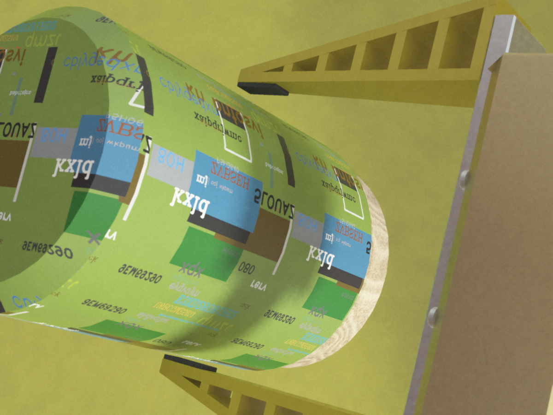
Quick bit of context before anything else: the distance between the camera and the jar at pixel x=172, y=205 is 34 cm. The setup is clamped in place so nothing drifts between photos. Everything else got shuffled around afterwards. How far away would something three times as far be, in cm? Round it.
102
